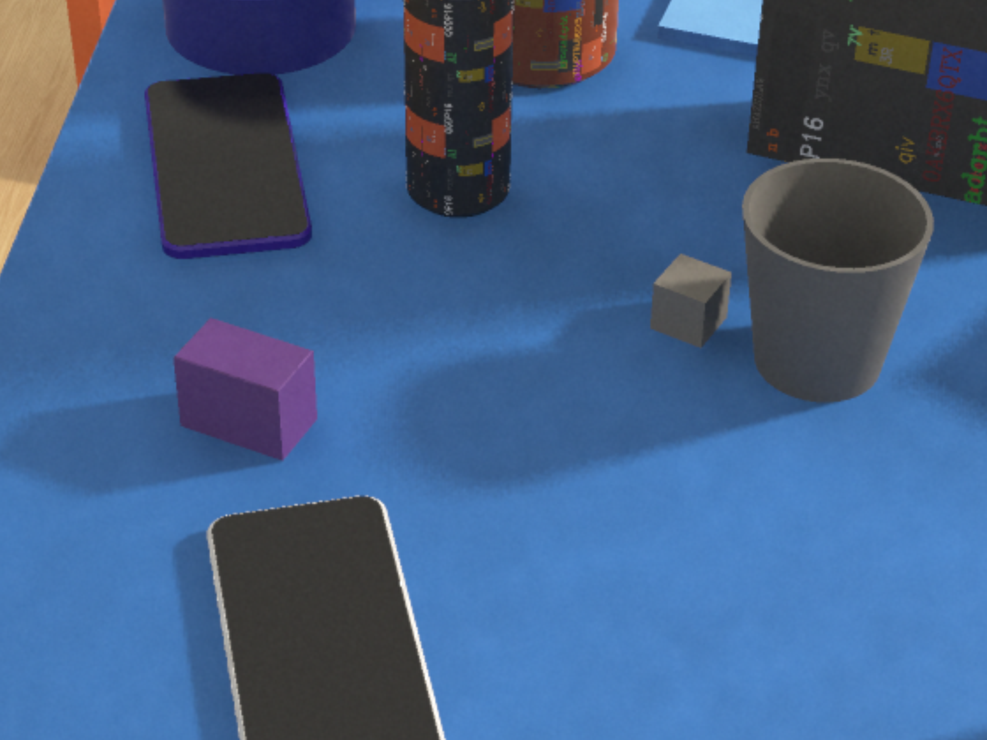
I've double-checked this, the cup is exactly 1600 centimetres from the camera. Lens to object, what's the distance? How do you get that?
1600 centimetres can't be right, so I'll go by the picture.
True size ≈ 7.4 cm
Edges: (748, 280), (913, 280)
Apparent size = 913 - 748 = 165 px
Focal length ≈ 2160 px
Depth = focal length × true size / apparent size = 2160 × 7.4 / 165 = 96.9 cm
